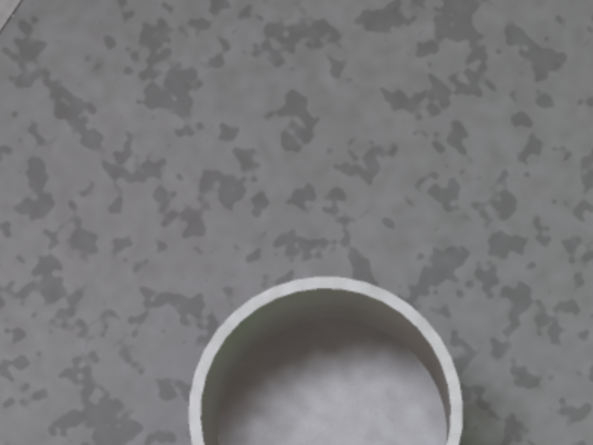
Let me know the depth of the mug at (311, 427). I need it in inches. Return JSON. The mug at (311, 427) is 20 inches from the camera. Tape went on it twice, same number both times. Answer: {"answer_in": 20}
